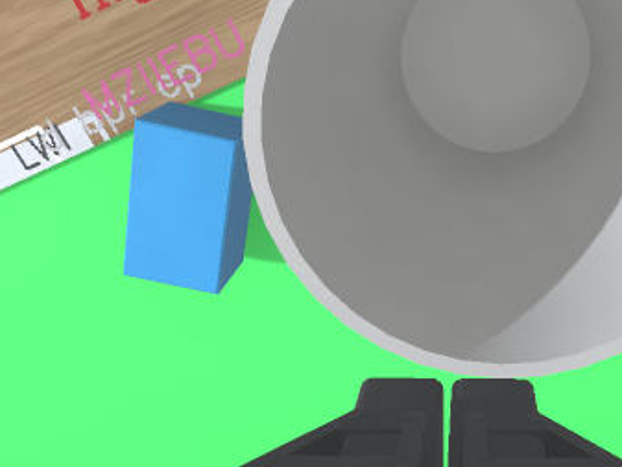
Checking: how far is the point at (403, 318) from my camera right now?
The point at (403, 318) sits about 0.148 m away.
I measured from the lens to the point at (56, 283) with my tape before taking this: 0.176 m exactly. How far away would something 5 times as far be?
It works out to 0.88 m.
